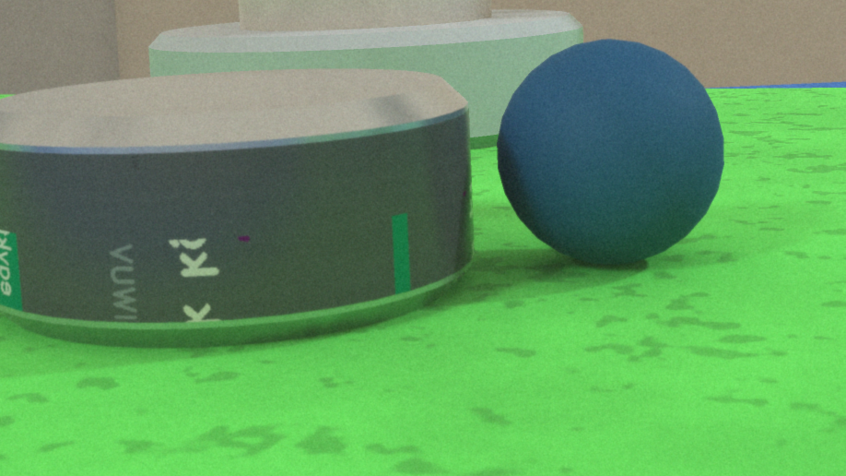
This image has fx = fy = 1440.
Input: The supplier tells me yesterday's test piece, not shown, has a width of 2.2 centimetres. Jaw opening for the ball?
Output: It measures about 3.9 centimetres.
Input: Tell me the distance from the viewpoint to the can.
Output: 20.7 centimetres, roughly.
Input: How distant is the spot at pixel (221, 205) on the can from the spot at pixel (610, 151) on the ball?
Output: ~6.8 centimetres
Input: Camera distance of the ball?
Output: Its depth is about 23.6 centimetres.
